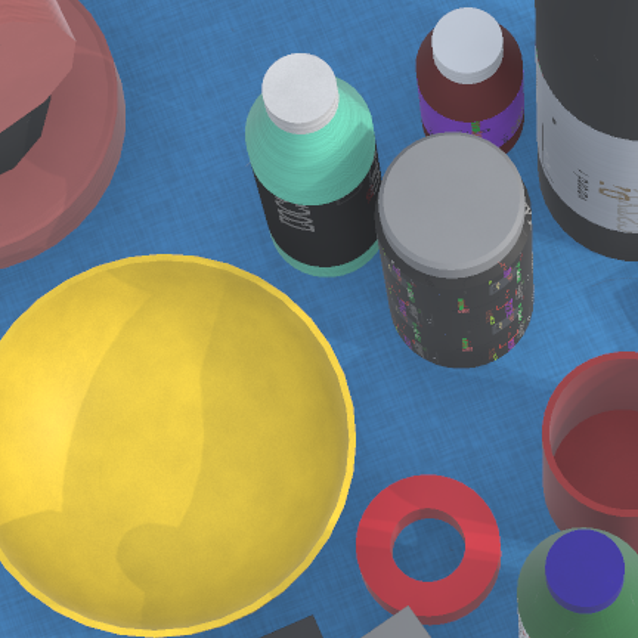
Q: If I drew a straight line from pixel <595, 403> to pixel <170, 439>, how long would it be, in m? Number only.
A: 0.19
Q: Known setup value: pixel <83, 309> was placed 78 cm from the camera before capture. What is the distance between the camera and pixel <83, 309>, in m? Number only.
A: 0.78
